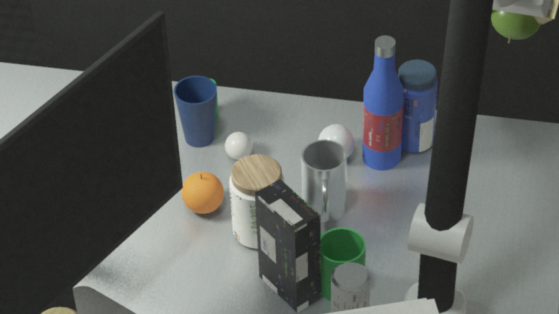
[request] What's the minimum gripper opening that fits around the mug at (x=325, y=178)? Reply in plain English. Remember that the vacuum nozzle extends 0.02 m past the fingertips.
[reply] 0.07 m, roughly.
